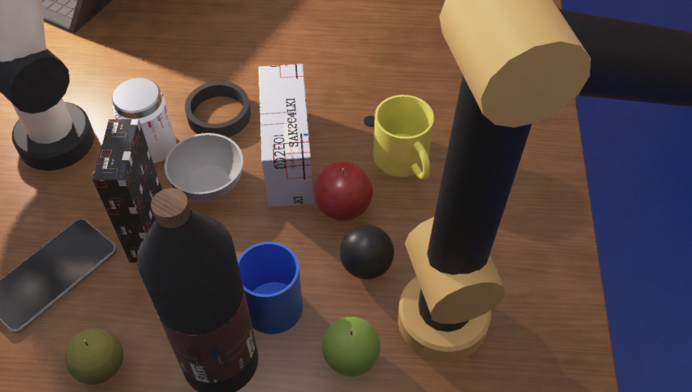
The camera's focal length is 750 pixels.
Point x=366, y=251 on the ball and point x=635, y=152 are 125 cm apart.
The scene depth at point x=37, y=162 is 102.5 cm.
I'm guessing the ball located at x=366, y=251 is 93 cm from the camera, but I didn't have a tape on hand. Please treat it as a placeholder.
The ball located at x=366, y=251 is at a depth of 88.9 cm.
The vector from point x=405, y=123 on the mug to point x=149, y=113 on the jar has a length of 34.8 cm.
